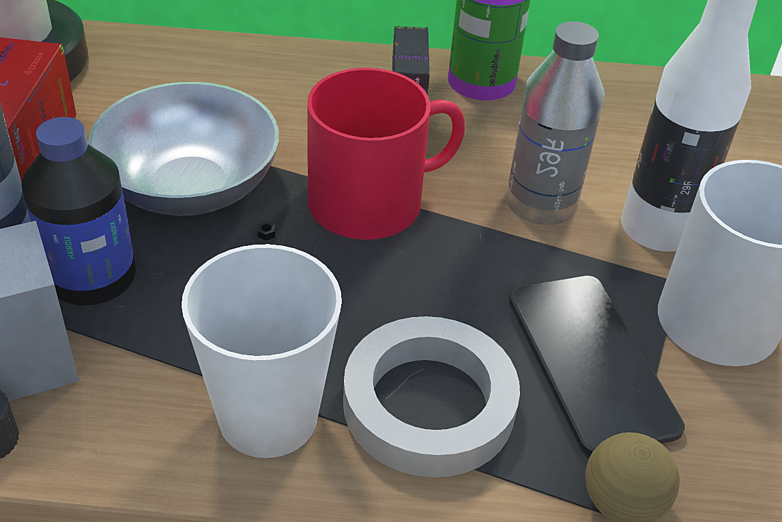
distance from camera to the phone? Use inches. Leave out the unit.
27
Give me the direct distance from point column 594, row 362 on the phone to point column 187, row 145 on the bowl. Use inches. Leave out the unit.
14.9
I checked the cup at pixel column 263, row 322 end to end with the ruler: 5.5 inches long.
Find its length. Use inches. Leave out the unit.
5.5
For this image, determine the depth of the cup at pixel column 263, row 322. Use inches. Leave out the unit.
27.4
